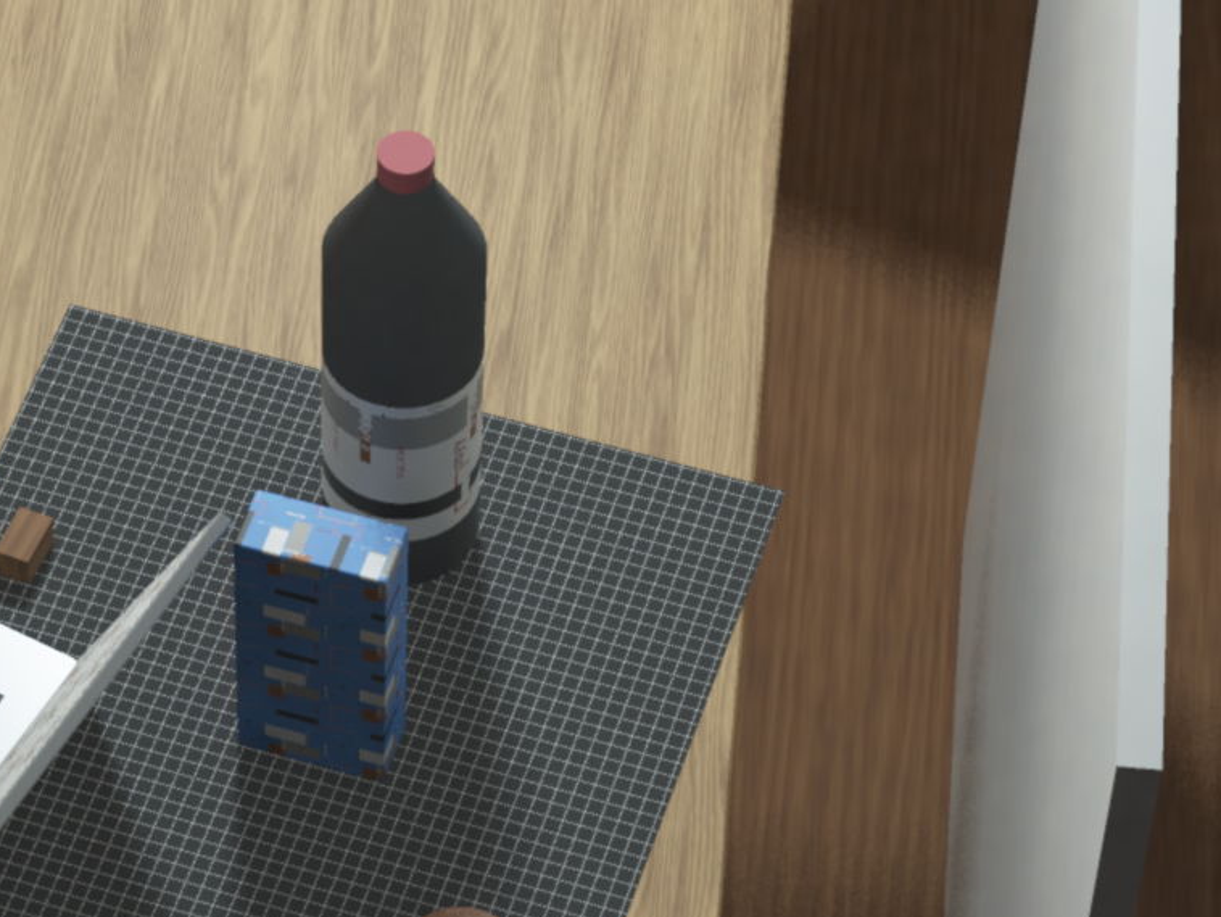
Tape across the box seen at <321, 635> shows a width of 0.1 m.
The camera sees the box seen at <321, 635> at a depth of 3.4 m.
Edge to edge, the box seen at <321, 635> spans 0.1 m.
